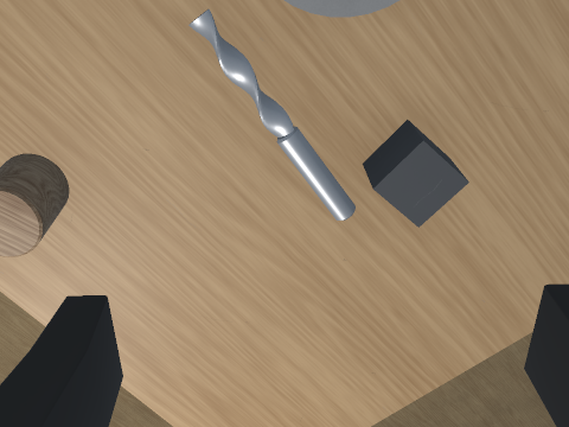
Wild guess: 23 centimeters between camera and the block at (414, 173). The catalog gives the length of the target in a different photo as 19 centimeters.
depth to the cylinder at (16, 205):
26.1 centimeters
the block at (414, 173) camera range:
27.5 centimeters
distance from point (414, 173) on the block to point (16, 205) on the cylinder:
18.5 centimeters
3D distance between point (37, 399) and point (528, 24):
26.9 centimeters
